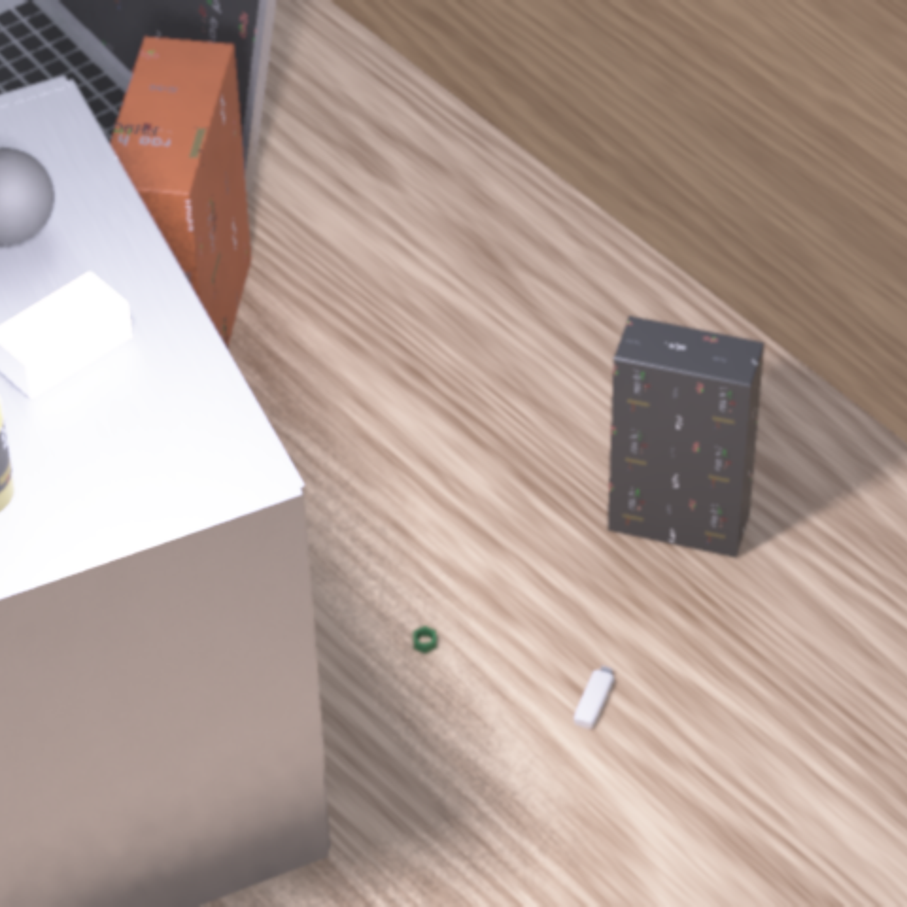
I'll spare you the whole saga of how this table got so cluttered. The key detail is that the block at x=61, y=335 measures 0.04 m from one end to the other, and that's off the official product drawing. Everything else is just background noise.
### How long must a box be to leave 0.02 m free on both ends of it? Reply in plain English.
Going by the figure you gave, it's 0.08 m.

